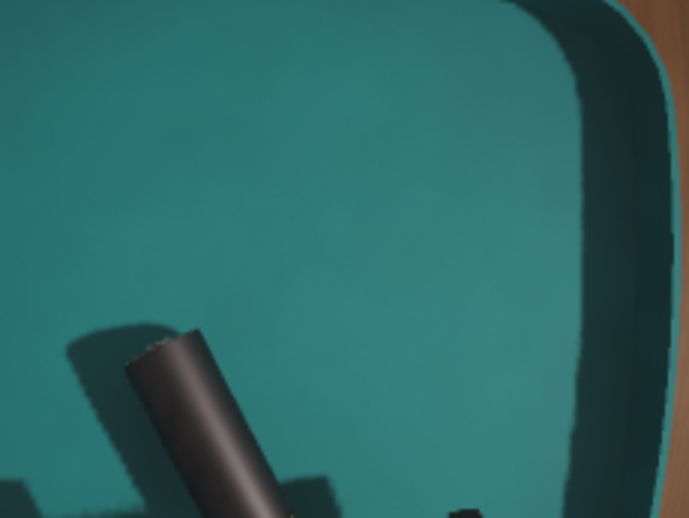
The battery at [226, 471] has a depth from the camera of 13.2 cm.
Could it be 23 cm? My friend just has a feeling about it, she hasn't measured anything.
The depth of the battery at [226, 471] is 13.2 cm.
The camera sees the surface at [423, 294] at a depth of 16.5 cm.
